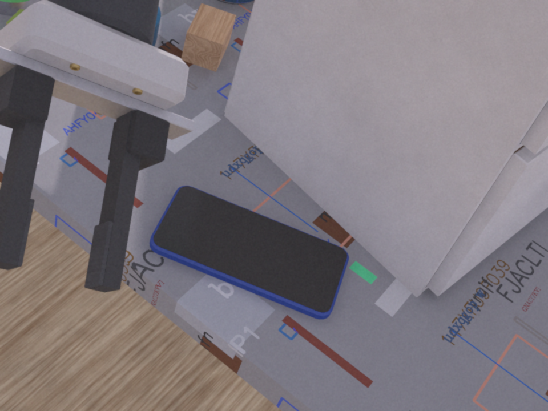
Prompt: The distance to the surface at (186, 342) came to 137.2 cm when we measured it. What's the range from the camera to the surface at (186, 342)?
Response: 137.2 cm

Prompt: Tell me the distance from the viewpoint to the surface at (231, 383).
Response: 134.4 cm

